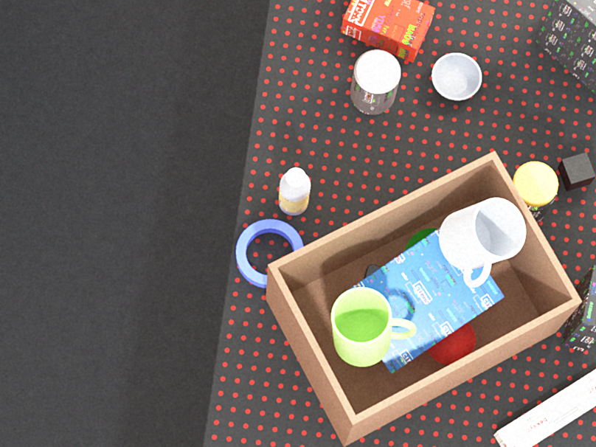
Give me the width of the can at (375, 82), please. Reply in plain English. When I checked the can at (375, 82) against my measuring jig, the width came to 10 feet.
I think there's been a mix-up: it looks like 0.2 feet, not 10 feet.
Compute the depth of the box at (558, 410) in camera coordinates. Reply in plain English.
It's 8.4 feet away.
